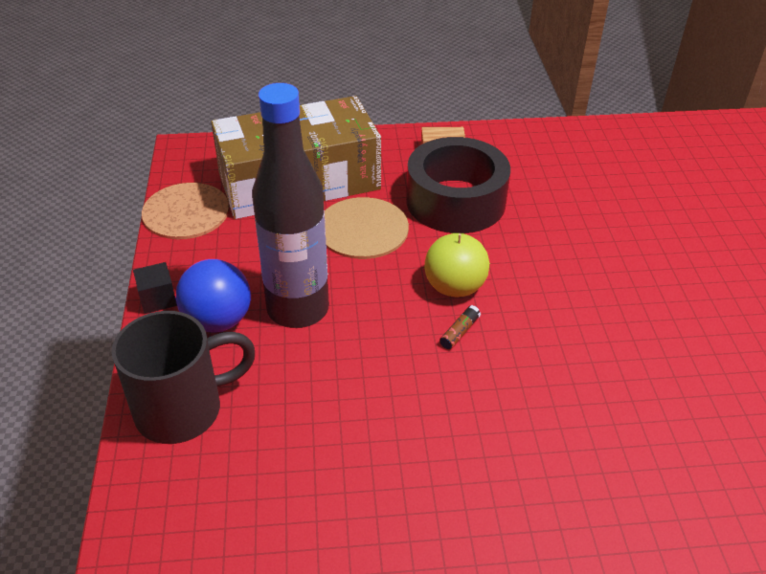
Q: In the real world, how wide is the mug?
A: 100 mm.
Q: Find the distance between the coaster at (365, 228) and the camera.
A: 868 mm.
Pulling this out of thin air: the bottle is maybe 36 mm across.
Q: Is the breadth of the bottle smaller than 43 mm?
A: No.
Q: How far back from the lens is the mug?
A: 638 mm.
